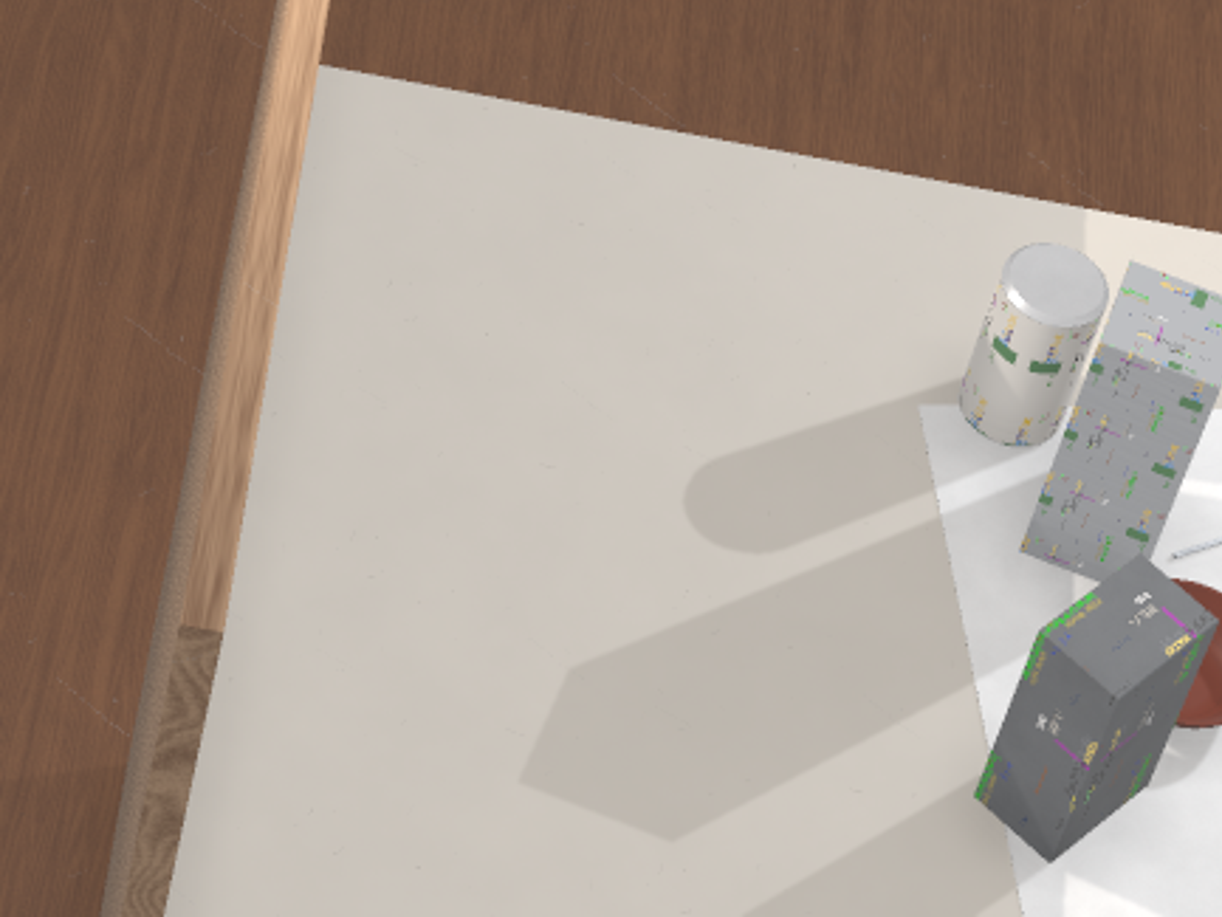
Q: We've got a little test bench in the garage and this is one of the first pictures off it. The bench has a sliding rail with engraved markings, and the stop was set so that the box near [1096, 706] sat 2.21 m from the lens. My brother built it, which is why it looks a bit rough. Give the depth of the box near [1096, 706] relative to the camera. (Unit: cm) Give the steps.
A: Distance ~ 221.0 cm (as stated)
No estimate is needed, so the answer is 221.0 cm.
